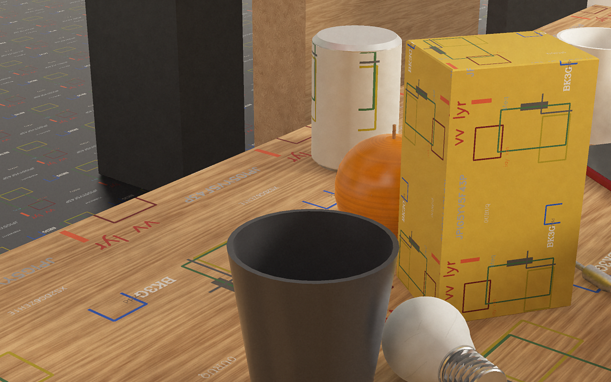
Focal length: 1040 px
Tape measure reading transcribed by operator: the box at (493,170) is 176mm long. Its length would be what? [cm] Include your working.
Real size ~ 17.6 cm (your figure)
So the length is 17.6 cm.
